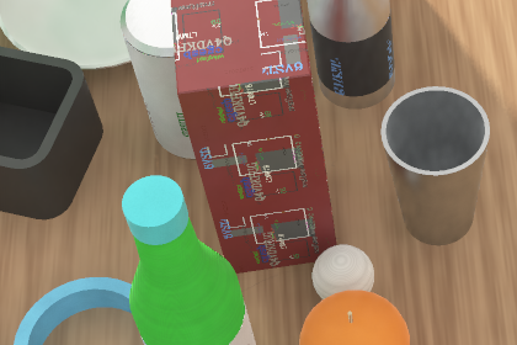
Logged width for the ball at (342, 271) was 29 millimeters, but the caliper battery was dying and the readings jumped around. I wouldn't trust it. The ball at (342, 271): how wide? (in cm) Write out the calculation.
Distance ≈ 91.0 cm
Edges: (313, 275), (372, 265)
Size in pixels = √((372 - 313)² + (275 - 265)²) = 60 px
Focal length ≈ 1440 px
Actual size = distance · size in pixels / focal length = 91.0 · 60 / 1440 = 3.8 cm
